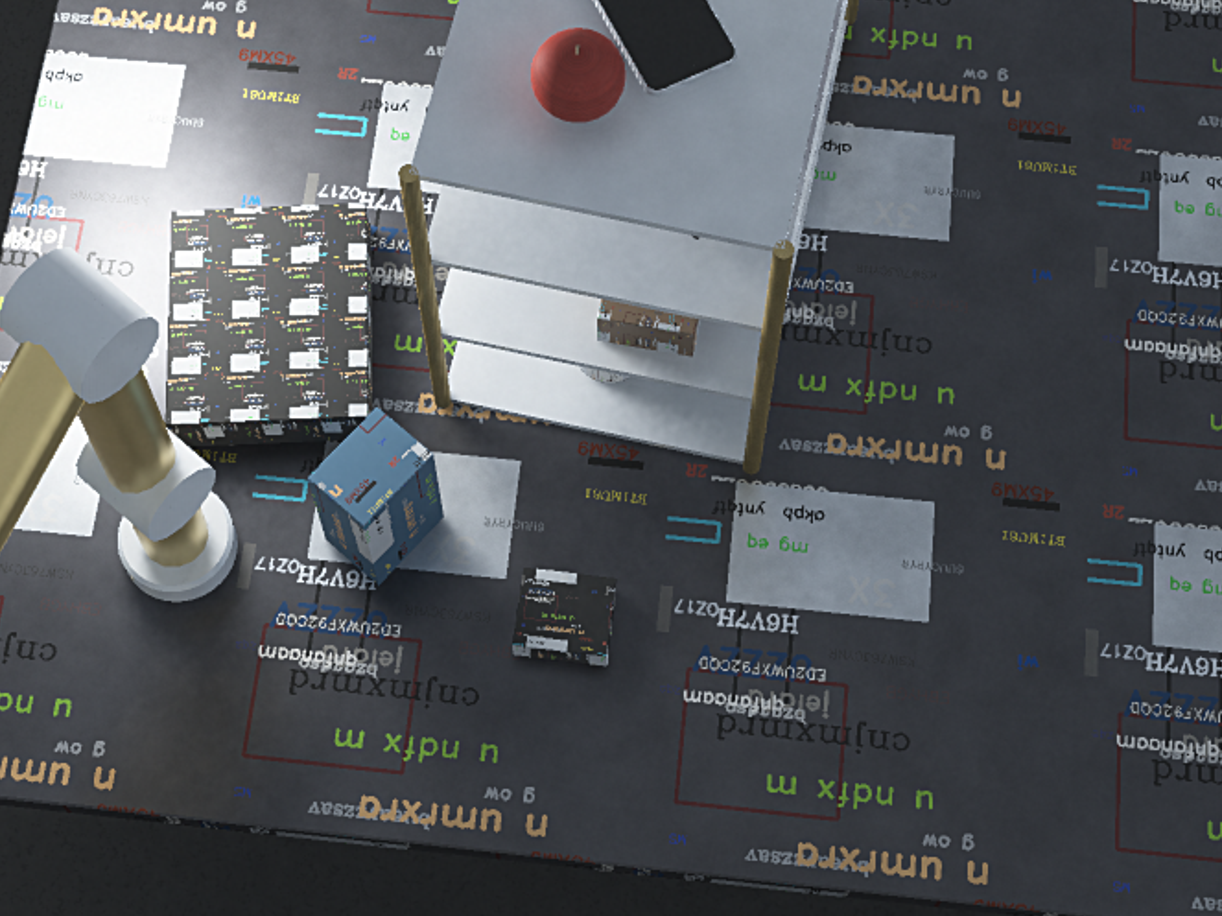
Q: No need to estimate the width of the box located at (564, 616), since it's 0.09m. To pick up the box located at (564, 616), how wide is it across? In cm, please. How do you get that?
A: Actual span = 9.0 cm, as given
There's nothing to calculate: the width is 9.0 cm.
